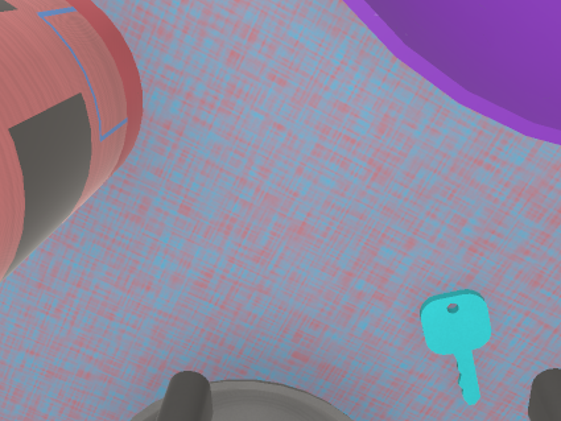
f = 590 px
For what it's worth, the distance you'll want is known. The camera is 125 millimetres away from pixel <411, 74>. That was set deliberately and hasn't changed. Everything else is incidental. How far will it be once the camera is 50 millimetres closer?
75 millimetres
